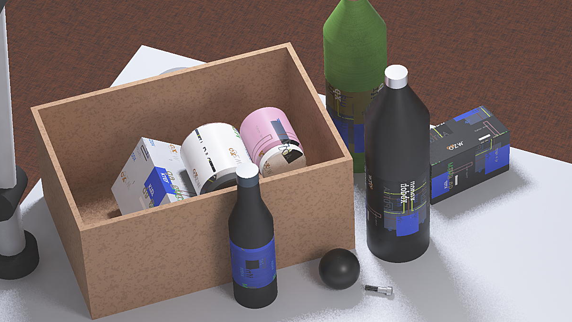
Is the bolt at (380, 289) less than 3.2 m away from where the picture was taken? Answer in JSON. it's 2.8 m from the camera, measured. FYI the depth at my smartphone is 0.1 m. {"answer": true}
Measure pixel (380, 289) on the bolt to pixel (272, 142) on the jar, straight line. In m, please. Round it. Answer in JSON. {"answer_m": 0.2}
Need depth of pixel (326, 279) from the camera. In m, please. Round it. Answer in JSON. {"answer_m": 2.8}
